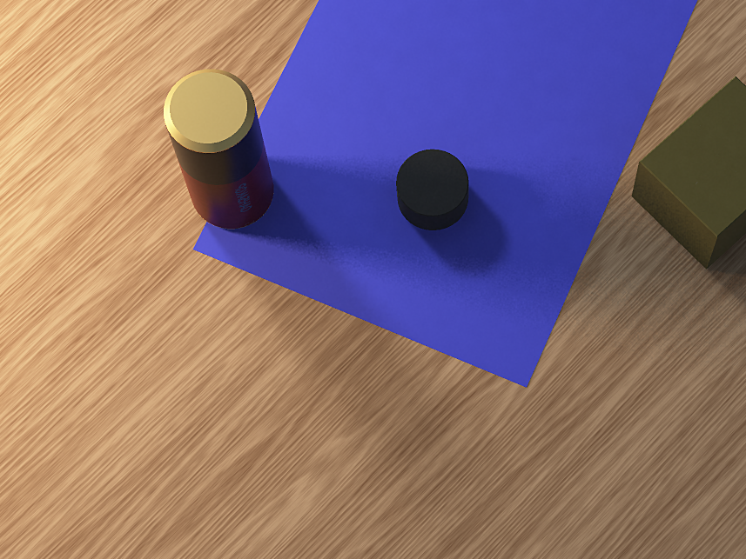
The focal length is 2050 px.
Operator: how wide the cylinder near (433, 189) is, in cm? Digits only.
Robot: 4.4
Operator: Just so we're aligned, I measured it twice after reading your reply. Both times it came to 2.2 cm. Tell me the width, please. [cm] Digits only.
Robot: 2.2
